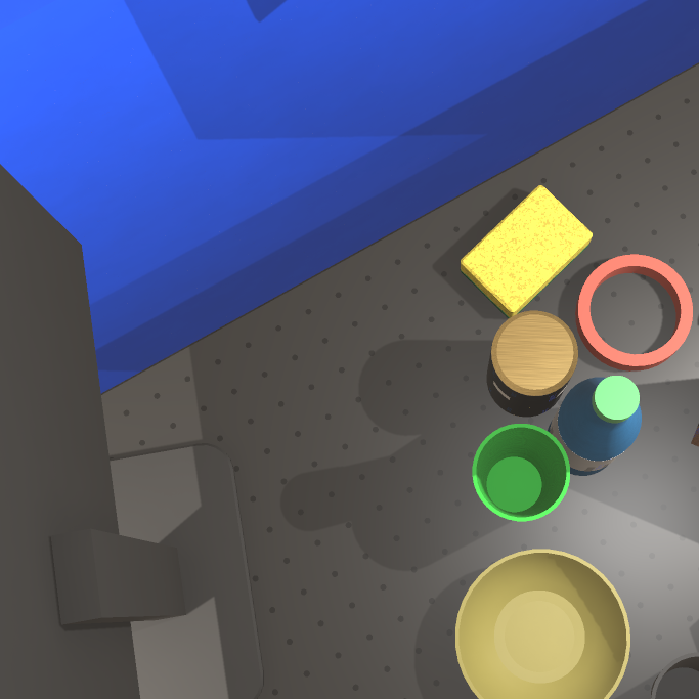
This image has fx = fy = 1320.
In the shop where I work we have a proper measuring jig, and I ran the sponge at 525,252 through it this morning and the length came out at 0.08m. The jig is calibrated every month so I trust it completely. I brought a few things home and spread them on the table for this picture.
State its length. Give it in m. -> 0.08m
